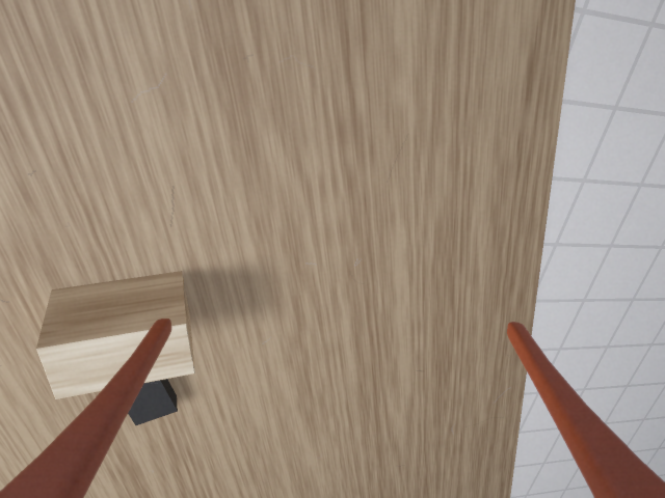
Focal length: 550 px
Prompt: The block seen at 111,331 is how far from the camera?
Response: 238 mm

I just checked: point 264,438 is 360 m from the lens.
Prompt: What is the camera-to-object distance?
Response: About 358 mm, going by the photo. Is 360 m a typo?

